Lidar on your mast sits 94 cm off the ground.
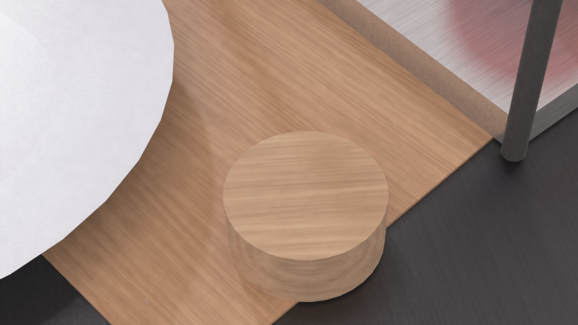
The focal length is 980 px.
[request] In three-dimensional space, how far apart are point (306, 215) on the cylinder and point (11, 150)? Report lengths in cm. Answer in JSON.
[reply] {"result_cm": 10.9}
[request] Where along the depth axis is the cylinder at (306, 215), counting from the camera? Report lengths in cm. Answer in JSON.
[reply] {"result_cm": 28.7}
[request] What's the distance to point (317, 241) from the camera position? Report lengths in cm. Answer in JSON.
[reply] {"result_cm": 28.1}
